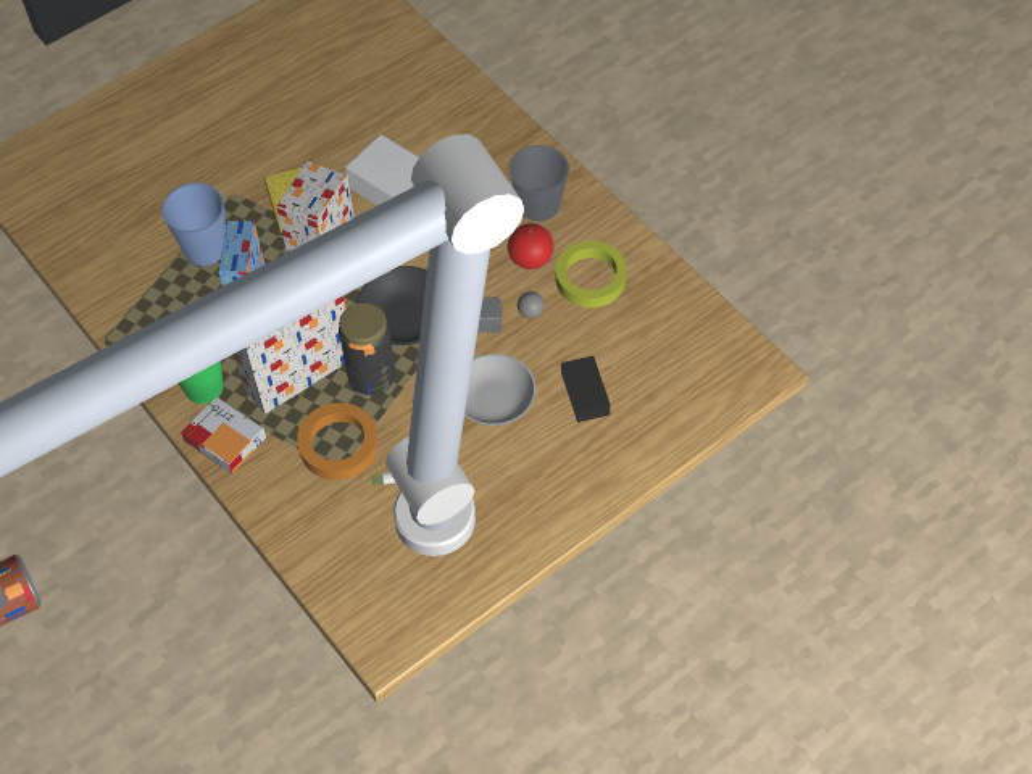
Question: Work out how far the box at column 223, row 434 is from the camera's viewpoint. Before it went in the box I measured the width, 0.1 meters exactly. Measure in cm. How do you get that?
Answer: True size = 10.0 cm (your figure)
Opposite edges: (196, 416), (251, 453)
Size in pixels = sqrt((251 - 196)^2 + (453 - 416)^2) = 66 px
Focal length ≈ 1590 px
Distance = focal length * true size / size in pixels = 1590 * 10.0 / 66 = 240.9 cm
